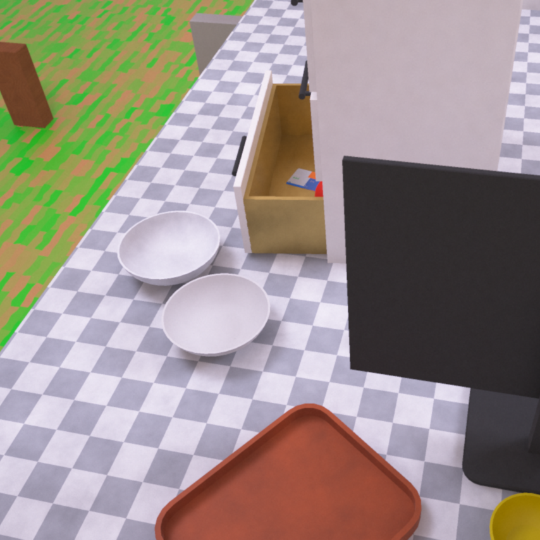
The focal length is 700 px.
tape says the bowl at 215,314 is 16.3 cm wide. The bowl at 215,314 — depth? It's 109.2 cm away.
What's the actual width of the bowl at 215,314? 16.3 cm, as you mentioned.
